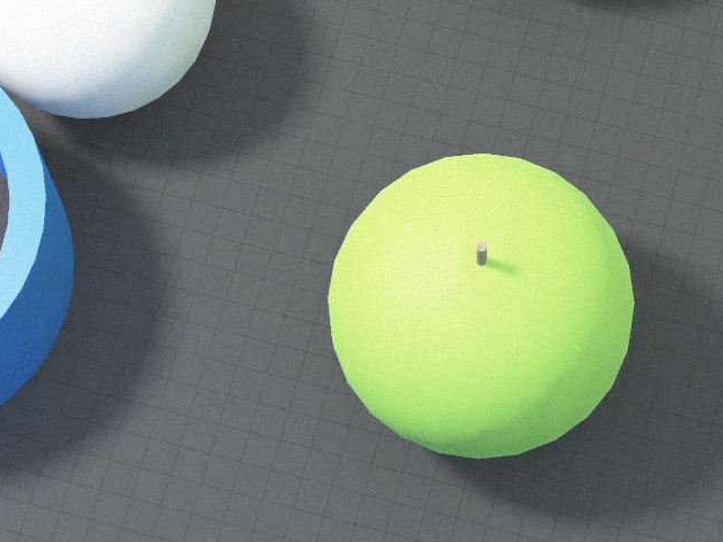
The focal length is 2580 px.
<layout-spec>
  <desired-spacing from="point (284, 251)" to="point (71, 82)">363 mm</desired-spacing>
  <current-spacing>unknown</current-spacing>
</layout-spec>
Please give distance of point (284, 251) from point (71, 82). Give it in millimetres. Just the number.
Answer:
74
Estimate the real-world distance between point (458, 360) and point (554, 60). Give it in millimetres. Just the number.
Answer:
124
